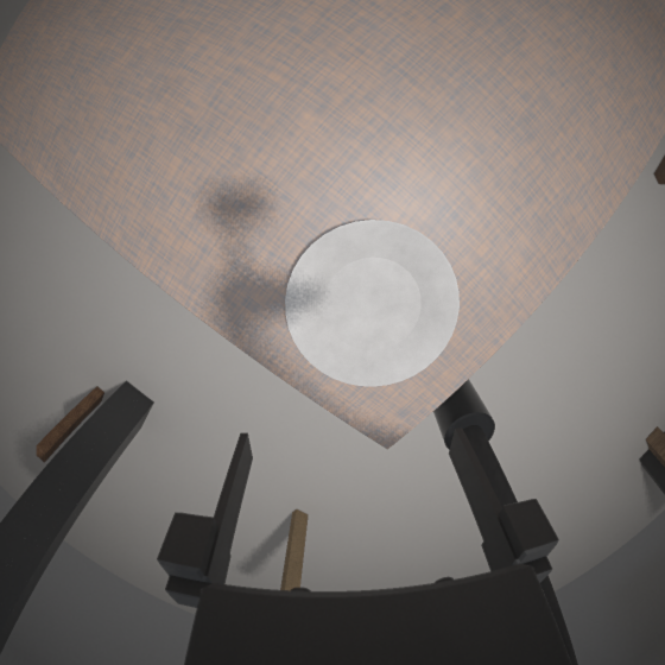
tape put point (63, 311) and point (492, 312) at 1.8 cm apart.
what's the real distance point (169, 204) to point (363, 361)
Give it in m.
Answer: 0.343 metres.
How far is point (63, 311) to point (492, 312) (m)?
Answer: About 1.759 metres, going by the photo. Is 1.8 cm a typo?
